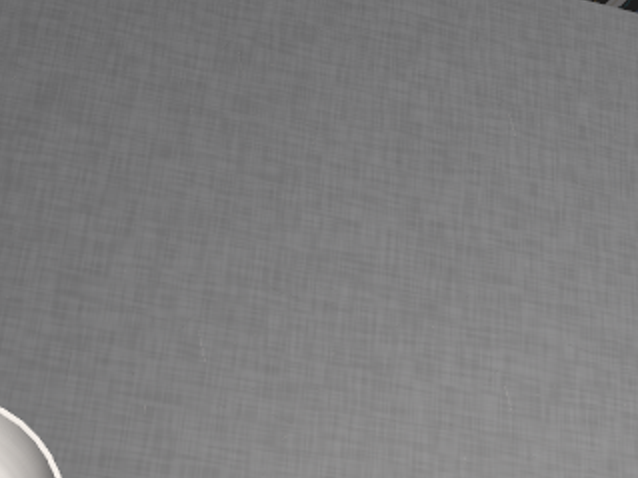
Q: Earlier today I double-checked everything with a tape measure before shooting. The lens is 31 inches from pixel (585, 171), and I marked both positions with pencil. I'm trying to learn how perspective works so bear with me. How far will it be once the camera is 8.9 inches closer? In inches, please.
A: 22.1 inches
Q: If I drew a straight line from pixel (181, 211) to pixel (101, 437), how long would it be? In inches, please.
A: Approximately 8.5 inches
